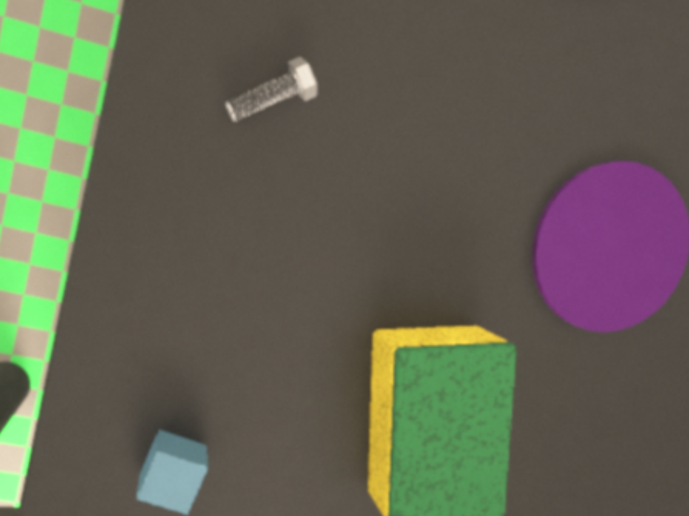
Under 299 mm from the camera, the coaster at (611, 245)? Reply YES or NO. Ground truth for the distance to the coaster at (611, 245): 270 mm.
YES

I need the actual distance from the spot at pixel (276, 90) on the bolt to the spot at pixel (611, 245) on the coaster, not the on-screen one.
A string stretched from the spot at pixel (276, 90) on the bolt to the spot at pixel (611, 245) on the coaster would measure 156 mm.

